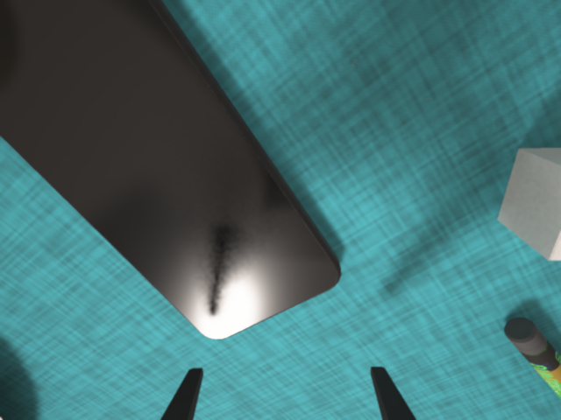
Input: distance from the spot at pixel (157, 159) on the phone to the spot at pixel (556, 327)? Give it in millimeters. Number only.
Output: 192
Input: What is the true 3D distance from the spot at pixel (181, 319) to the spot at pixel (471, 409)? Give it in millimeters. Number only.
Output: 168
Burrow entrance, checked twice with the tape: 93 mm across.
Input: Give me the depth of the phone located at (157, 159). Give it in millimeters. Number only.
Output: 111
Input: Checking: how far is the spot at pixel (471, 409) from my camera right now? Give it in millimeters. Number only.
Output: 177
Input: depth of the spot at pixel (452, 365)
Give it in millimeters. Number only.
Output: 162
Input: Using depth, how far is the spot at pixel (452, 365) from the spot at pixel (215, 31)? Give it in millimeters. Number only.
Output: 186
